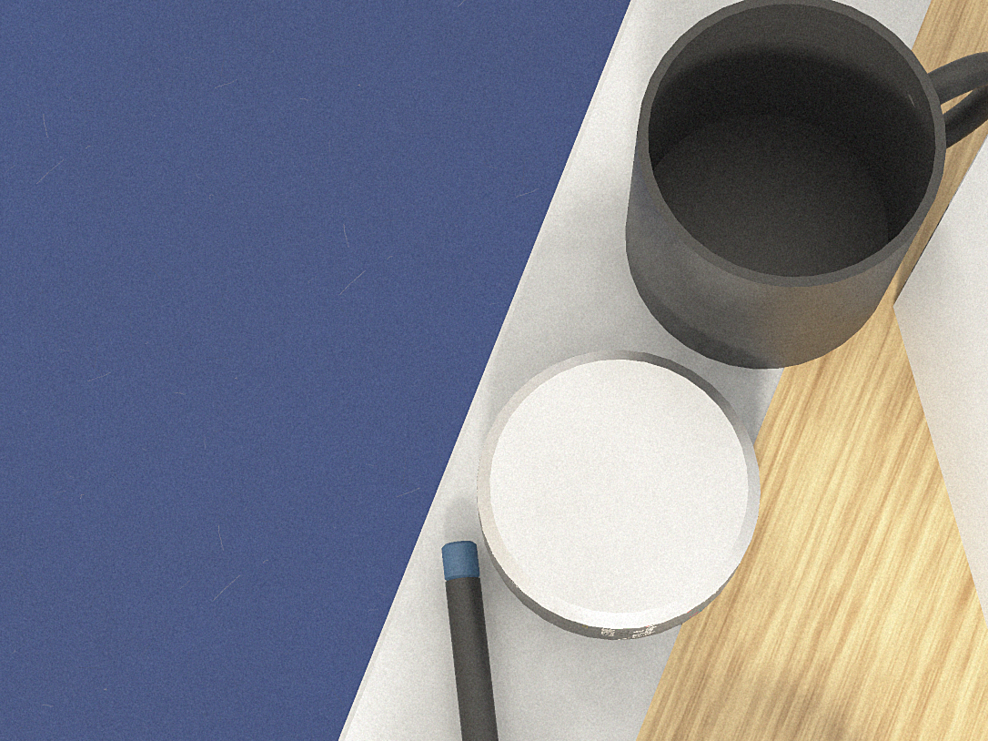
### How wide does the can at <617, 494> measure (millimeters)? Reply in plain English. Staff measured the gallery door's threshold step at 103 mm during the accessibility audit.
Looks like 84 mm.

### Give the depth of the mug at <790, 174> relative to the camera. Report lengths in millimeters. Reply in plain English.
Around 744 mm.

